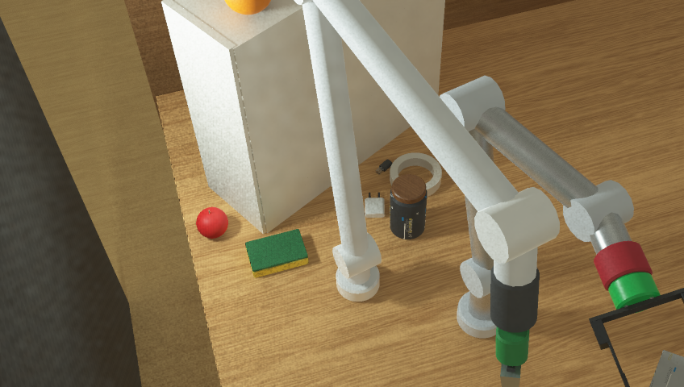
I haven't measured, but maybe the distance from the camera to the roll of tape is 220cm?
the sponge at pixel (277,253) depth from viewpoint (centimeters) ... 154
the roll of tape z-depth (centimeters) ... 169
